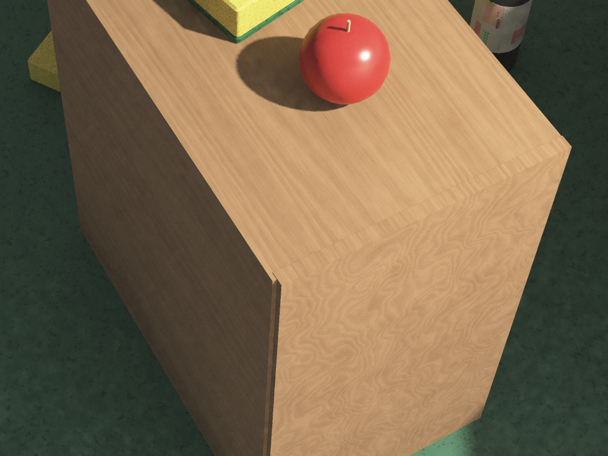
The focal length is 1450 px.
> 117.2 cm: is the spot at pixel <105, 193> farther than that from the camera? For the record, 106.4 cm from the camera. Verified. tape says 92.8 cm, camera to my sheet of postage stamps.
nope
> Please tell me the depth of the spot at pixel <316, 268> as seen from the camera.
around 78.4 cm
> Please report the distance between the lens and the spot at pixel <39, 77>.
around 127.9 cm
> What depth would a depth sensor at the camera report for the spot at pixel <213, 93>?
around 84.8 cm
